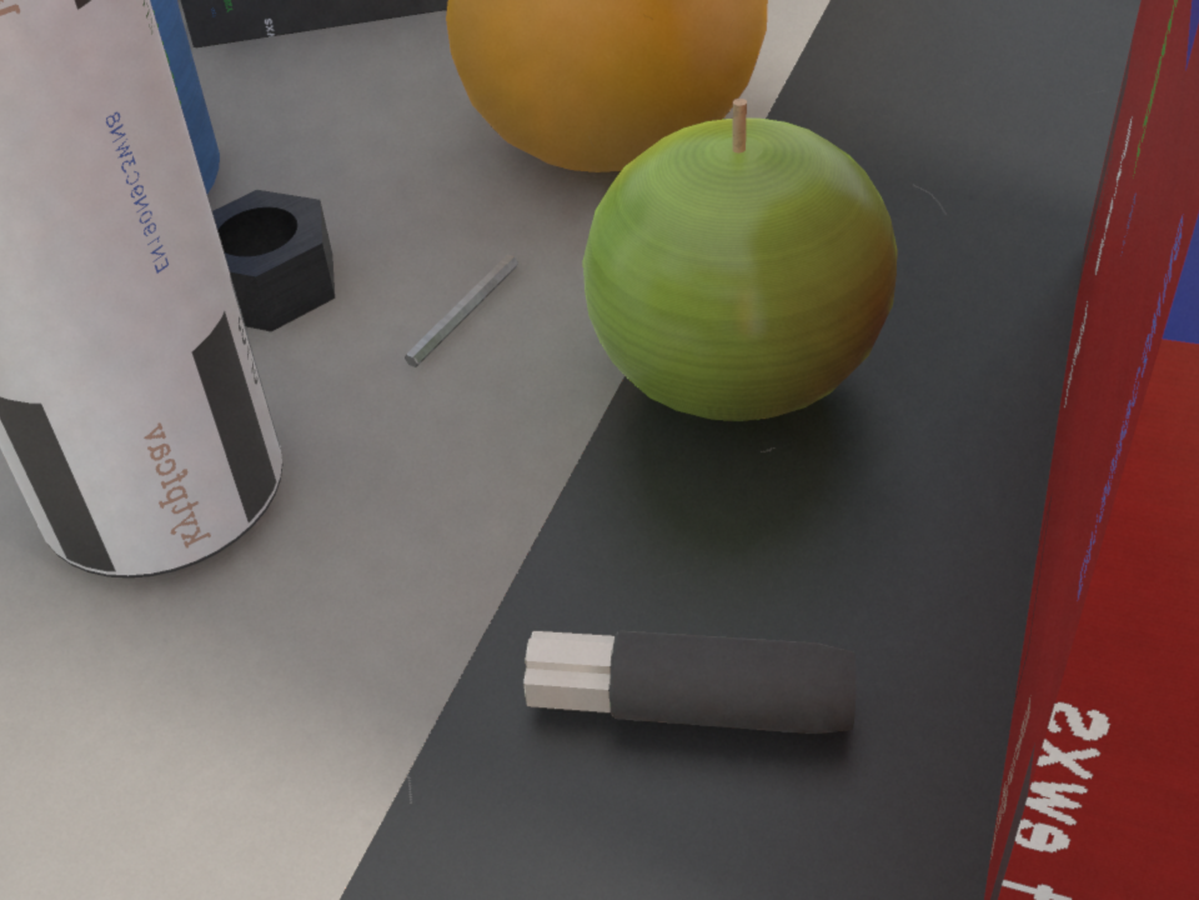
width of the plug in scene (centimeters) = 1.5
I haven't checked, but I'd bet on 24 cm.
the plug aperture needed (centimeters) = 1.5
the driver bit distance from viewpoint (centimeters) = 32.9
